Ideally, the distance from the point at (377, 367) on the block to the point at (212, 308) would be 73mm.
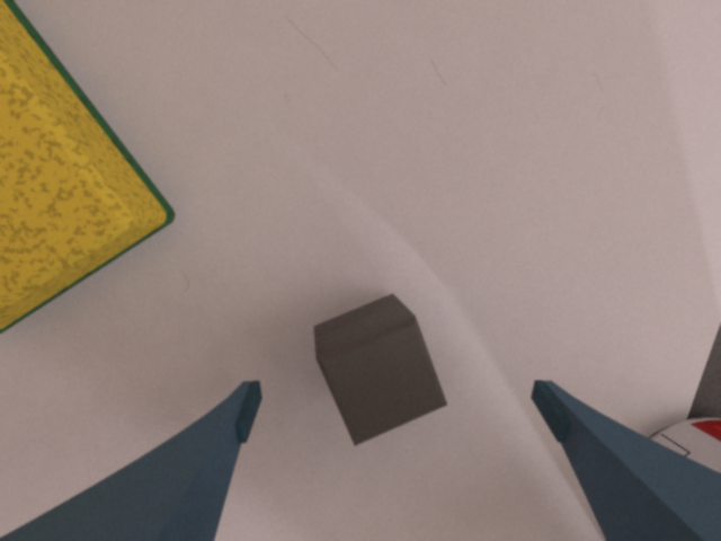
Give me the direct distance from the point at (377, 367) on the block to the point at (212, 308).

54mm

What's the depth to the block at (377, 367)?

92mm

